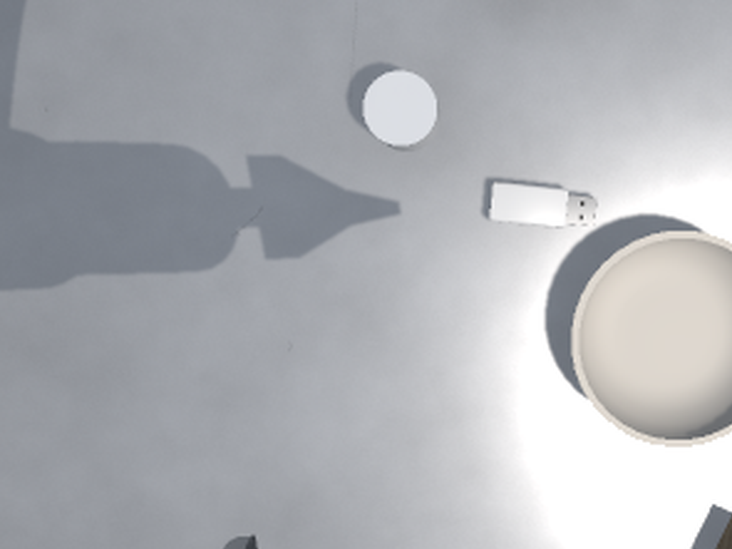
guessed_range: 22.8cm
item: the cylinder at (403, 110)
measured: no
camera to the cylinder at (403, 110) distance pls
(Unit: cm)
26.9

